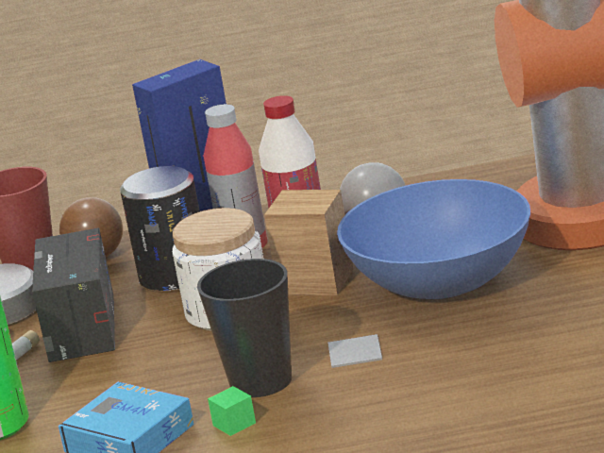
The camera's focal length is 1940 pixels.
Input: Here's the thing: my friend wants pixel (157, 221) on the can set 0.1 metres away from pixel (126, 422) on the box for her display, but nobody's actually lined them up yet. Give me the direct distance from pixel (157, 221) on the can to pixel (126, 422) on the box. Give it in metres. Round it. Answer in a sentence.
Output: I'd say 0.3 metres.
